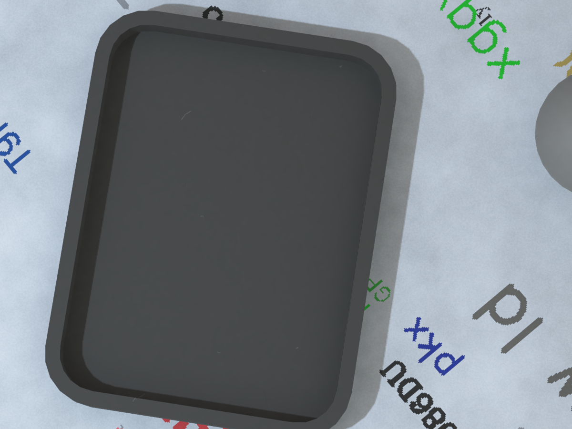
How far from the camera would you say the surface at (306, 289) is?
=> 1169 millimetres
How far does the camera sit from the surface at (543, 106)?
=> 1143 millimetres
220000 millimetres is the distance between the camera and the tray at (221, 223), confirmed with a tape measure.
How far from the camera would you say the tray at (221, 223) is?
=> Roughly 1173 millimetres. The 220000 millimetres figure must have the wrong number or unit.
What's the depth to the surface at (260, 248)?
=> 1171 millimetres
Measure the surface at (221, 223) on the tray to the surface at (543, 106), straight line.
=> 177 millimetres
